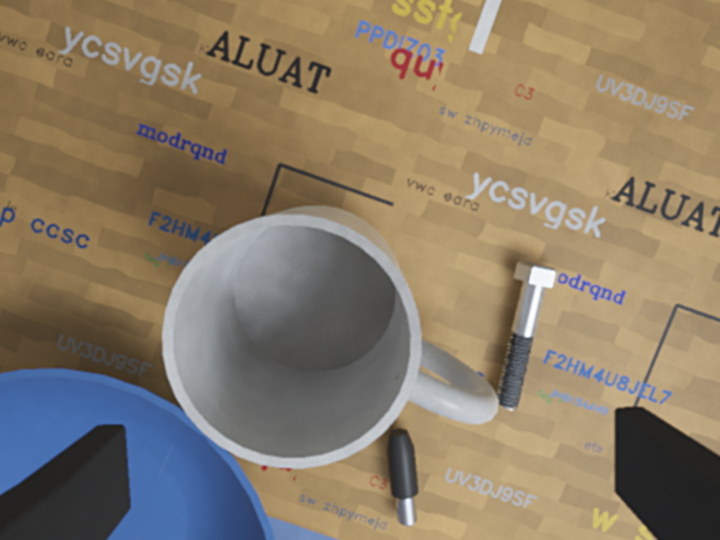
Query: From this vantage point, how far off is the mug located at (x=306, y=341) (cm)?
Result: 25.7 cm
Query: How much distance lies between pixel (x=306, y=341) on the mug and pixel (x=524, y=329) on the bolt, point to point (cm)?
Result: 9.1 cm
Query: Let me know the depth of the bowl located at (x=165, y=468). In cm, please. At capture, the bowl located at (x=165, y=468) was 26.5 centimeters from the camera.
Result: 26.5 cm
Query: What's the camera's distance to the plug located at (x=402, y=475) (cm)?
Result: 25.6 cm
